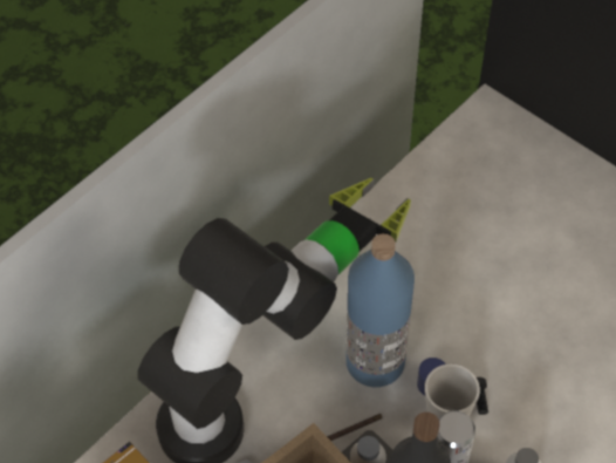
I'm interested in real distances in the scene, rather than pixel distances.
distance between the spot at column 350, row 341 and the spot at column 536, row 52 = 0.59 metres
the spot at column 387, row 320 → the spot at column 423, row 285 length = 0.27 metres
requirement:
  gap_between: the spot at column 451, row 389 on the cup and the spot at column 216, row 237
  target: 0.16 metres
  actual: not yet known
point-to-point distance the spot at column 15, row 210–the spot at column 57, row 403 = 1.18 metres
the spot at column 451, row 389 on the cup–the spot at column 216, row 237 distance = 0.44 metres
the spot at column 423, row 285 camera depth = 1.83 metres
